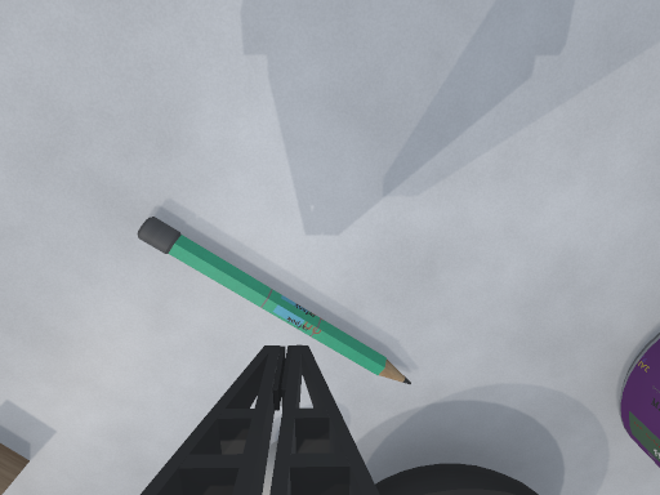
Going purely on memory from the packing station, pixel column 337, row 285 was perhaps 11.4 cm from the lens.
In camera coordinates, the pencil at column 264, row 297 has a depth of 13.3 cm.
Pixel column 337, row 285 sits 14.2 cm from the camera.
